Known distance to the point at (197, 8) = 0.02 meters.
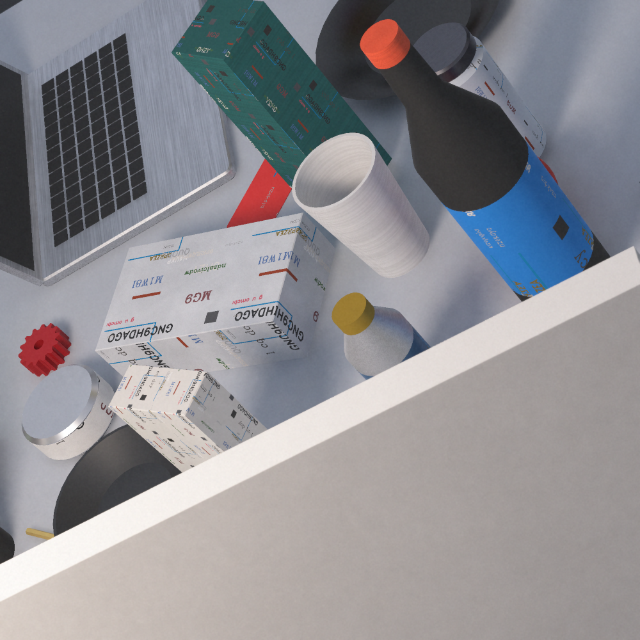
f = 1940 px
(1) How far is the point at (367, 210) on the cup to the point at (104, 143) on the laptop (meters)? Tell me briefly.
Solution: 0.48 meters or so.
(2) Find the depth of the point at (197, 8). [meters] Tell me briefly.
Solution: About 2.01 meters, going by the photo. Is 0.02 meters a typo?
